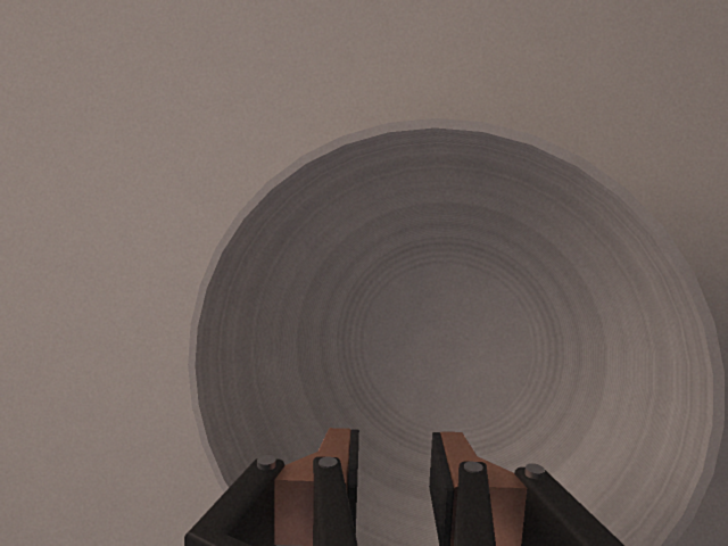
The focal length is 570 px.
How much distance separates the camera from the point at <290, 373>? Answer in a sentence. The depth is 247 mm.
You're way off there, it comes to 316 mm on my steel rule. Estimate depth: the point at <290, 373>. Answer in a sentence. You said it's 316 mm.
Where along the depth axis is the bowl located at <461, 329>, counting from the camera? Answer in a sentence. The camera is 311 mm from the bowl located at <461, 329>.
